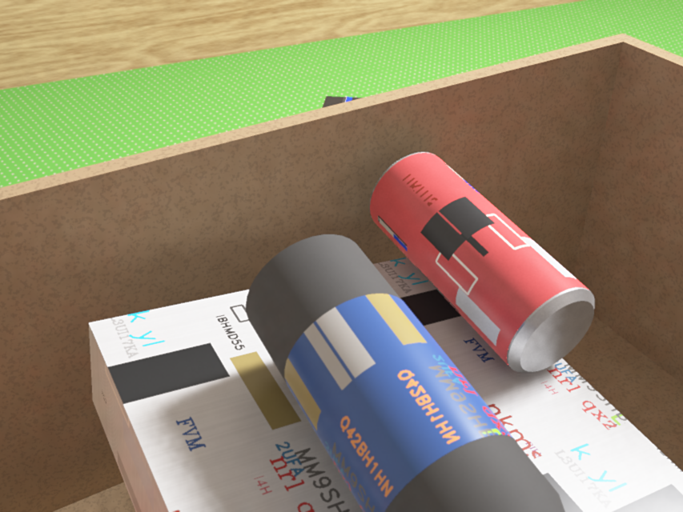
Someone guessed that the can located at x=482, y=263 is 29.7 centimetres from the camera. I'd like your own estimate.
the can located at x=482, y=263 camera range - 37.8 centimetres
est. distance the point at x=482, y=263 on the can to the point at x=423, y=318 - 5.2 centimetres
